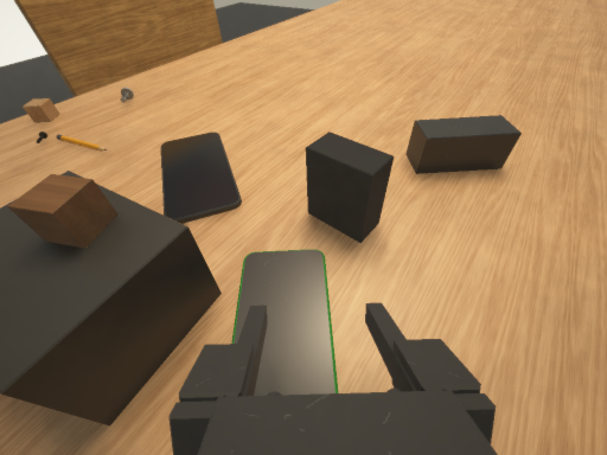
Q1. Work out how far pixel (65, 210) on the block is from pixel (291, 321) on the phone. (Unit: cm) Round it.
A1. 14

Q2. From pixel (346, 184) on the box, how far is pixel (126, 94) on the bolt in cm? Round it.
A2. 46

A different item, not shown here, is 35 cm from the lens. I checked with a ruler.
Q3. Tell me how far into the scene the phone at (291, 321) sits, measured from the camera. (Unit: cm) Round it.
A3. 20

